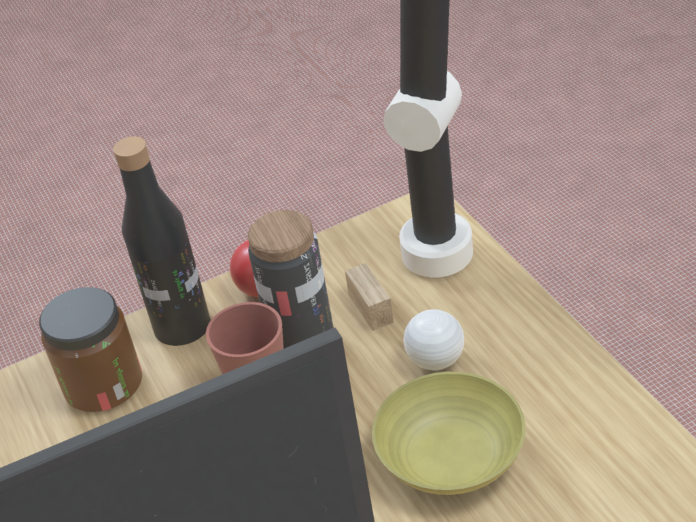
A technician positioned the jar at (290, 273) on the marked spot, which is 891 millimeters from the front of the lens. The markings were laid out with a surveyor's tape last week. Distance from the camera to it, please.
The distance from the camera to the jar at (290, 273) is 891 millimeters.
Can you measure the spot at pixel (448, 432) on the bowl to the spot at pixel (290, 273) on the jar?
The distance from the spot at pixel (448, 432) on the bowl to the spot at pixel (290, 273) on the jar is 159 millimeters.
